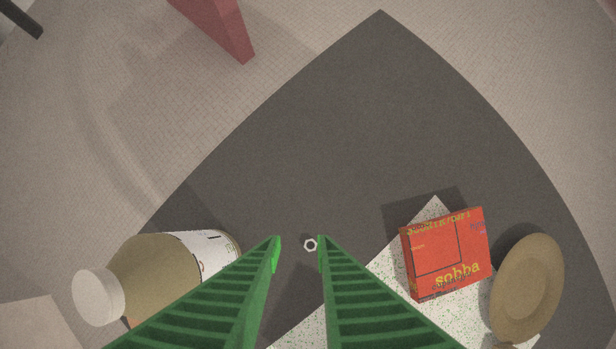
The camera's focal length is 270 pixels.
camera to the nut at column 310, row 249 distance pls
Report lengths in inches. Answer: 10.7 inches
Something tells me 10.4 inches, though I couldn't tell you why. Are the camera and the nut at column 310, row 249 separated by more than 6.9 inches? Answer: yes
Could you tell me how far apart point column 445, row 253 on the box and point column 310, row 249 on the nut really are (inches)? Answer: 5.6 inches
